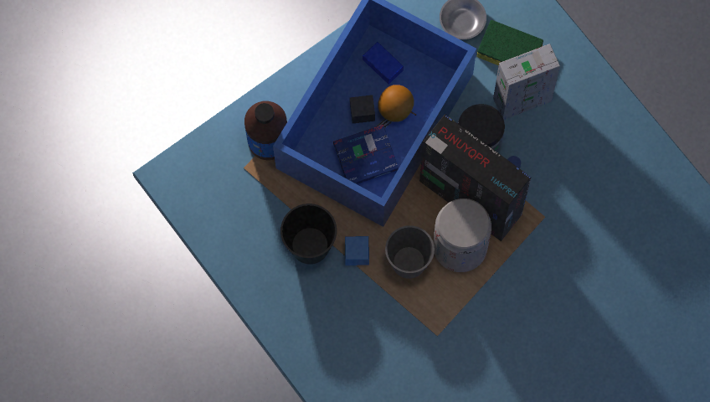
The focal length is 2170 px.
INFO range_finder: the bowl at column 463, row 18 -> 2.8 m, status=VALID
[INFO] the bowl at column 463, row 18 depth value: 2.8 m
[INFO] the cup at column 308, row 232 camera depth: 2.72 m
